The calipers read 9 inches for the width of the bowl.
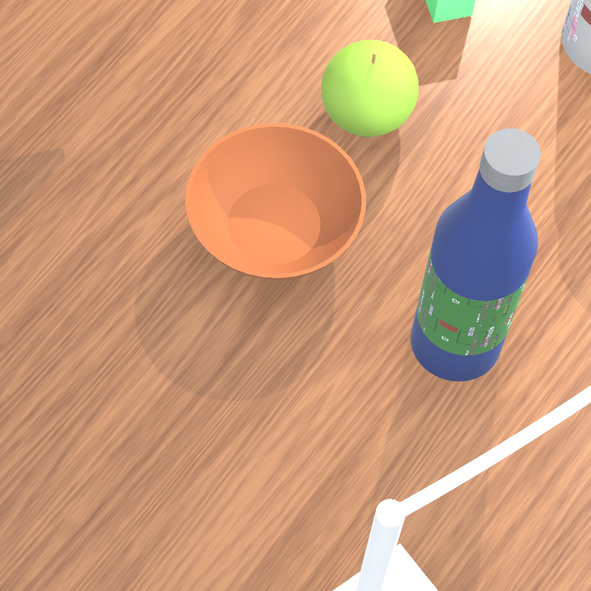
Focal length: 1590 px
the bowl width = 9 inches.
